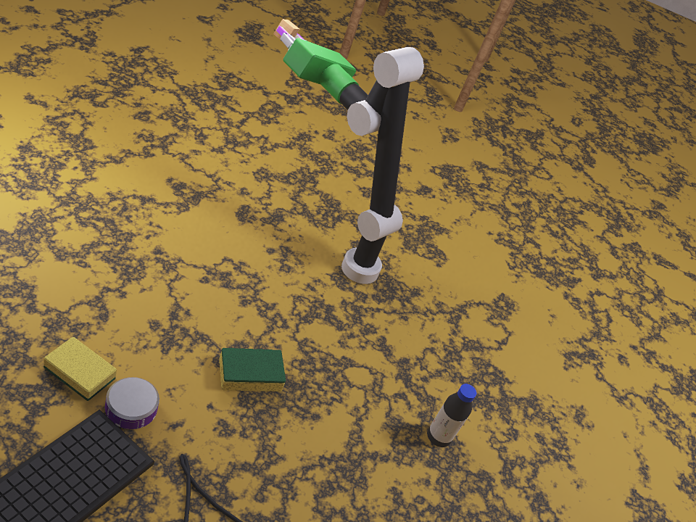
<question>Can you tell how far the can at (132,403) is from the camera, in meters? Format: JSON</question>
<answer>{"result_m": 1.28}</answer>
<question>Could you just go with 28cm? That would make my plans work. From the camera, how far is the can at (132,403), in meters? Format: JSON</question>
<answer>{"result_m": 1.28}</answer>
